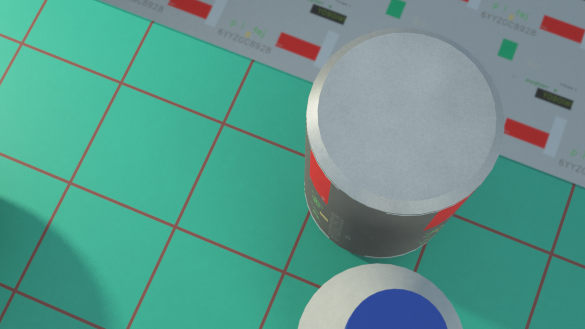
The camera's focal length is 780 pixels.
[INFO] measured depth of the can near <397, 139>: 28.4 cm
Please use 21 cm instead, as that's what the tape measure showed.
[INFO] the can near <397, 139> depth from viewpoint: 21 cm
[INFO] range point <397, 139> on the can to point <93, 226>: 13.1 cm
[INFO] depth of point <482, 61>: 97.7 cm
